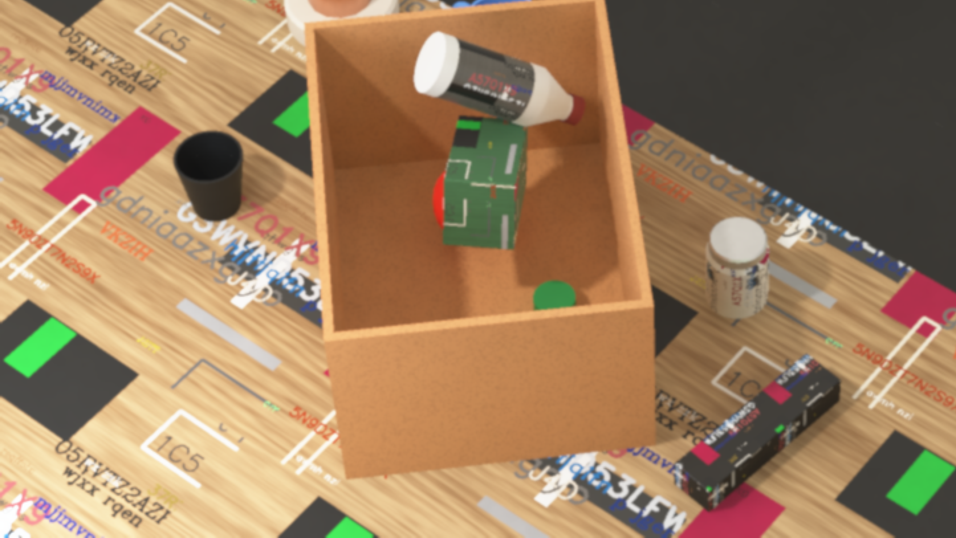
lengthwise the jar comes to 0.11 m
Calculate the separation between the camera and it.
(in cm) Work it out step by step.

True size ≈ 11.0 cm (your figure)
Edges: (737, 217), (737, 317)
Size in the image = 317 − 217 = 100 px
Focal length ≈ 2830 px
Depth = focal length × true size ÷ size in the image = 2830 × 11.0 ÷ 100 = 311.3 cm
